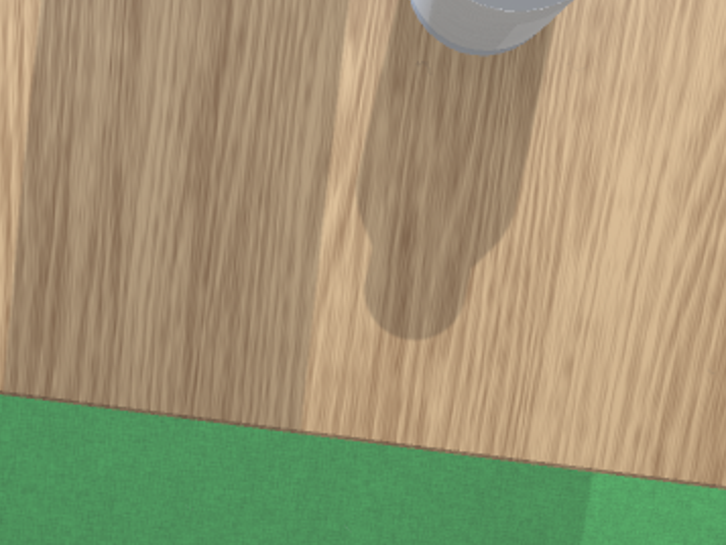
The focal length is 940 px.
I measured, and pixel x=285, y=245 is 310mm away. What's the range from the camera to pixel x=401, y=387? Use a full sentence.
In camera coordinates, pixel x=401, y=387 has a depth of 314mm.
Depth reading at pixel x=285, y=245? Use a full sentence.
The camera depth at pixel x=285, y=245 is 310mm.
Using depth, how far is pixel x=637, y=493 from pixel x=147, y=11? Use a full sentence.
The straight-line distance between pixel x=637, y=493 and pixel x=147, y=11 is 915mm.
